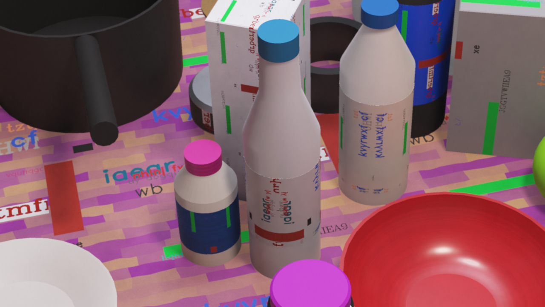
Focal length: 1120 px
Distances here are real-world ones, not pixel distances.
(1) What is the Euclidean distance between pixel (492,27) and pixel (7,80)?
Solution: Straight line: 0.45m.
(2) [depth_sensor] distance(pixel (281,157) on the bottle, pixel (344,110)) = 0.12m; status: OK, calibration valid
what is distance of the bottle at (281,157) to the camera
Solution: The camera is 0.83m from the bottle at (281,157).
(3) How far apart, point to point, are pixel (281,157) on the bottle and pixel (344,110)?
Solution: I get 0.12m.
